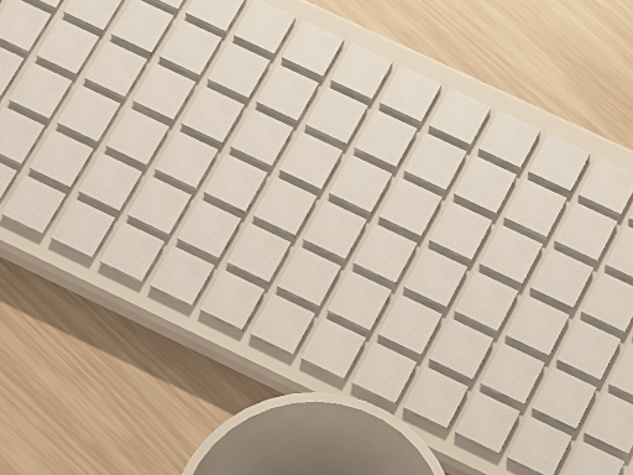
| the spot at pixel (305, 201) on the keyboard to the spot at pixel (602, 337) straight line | 11.1 cm. |
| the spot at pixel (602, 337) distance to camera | 80.6 cm. |
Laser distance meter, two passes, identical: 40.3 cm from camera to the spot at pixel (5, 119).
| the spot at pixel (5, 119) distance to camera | 40.3 cm. |
